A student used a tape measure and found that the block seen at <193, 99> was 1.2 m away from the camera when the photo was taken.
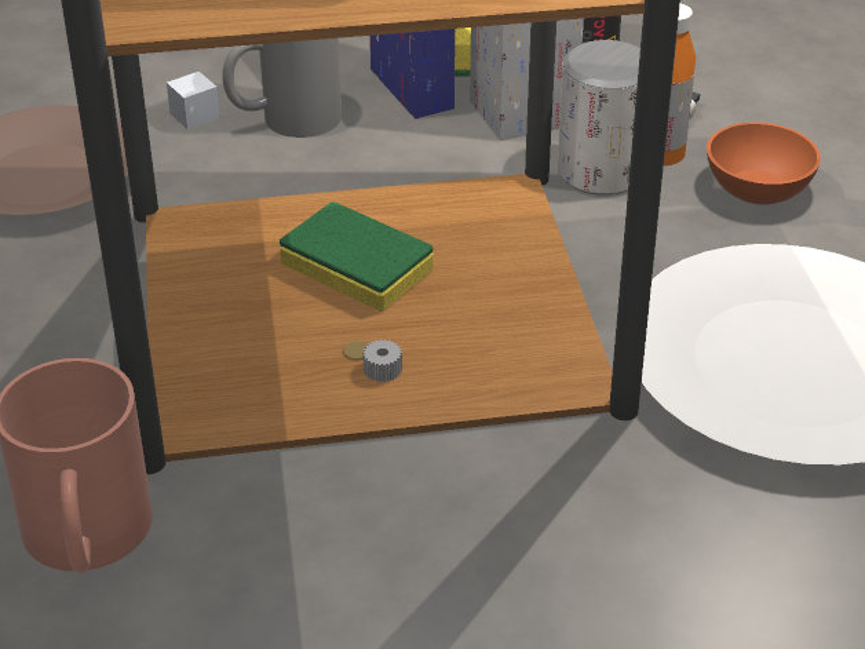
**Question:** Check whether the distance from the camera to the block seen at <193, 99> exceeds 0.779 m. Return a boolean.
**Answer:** True

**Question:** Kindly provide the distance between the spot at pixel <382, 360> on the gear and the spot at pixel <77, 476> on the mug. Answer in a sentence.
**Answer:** I get 0.22 m.

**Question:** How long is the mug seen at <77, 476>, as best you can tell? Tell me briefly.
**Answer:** 0.115 m.

